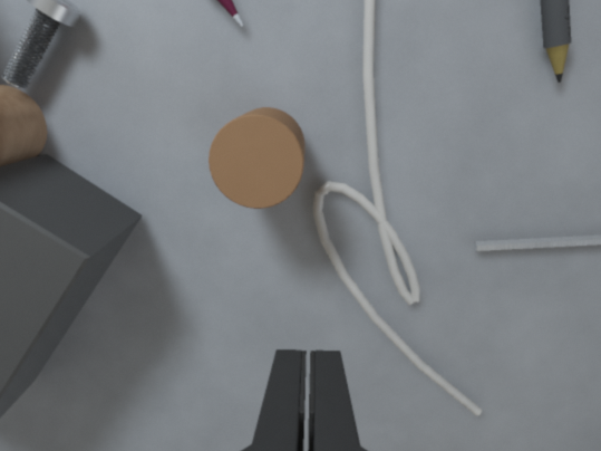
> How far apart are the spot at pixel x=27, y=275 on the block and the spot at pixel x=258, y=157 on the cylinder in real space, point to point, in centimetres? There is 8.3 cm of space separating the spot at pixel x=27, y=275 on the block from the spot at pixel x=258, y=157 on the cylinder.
8.3 cm
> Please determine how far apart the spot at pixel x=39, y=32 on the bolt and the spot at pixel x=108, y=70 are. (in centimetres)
~2.4 cm
